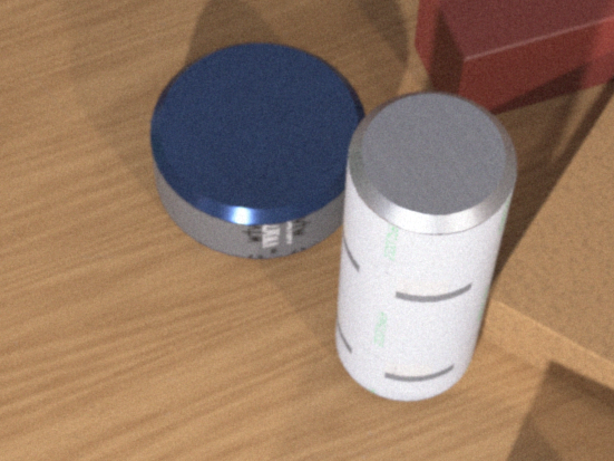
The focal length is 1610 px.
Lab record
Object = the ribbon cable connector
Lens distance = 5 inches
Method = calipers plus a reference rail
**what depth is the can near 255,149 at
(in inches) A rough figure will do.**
24 inches

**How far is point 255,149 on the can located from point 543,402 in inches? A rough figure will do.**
6 inches

